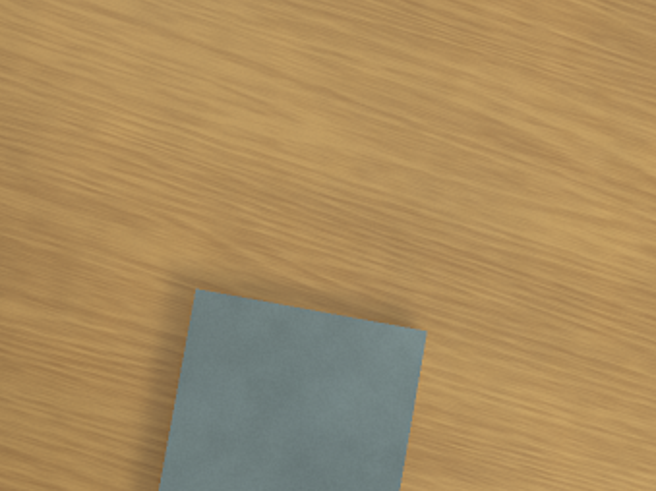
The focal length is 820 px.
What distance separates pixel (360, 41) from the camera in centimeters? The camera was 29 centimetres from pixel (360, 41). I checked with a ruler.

29 centimeters

